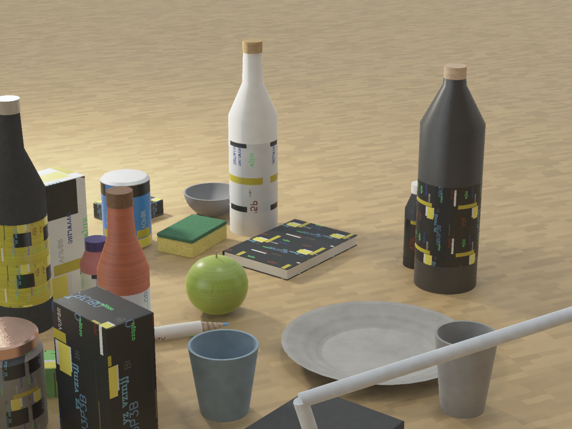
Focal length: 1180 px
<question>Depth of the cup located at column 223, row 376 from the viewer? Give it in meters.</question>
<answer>1.26</answer>
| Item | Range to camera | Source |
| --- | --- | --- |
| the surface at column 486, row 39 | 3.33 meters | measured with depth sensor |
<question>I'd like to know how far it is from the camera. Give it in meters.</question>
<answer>3.33</answer>
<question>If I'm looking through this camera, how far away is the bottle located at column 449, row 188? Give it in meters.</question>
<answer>1.57</answer>
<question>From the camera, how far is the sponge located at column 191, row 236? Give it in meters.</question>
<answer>1.75</answer>
